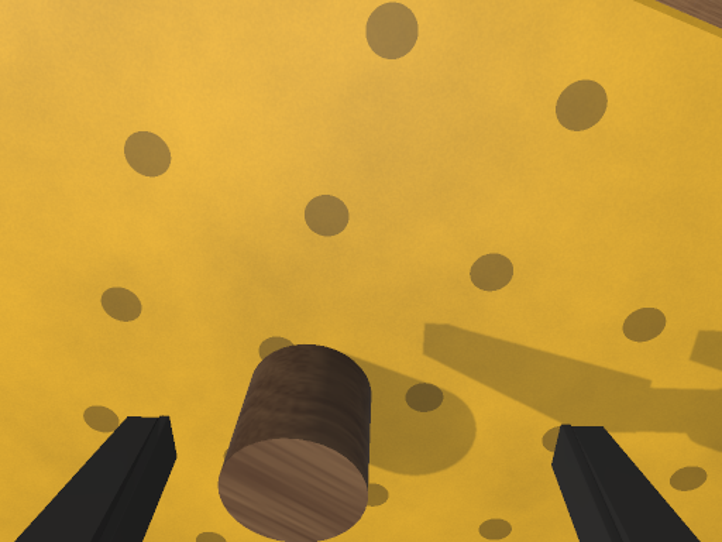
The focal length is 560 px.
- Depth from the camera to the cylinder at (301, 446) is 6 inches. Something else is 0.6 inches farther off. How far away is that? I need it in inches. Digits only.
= 6.6
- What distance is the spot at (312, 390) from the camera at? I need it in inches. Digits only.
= 6.7
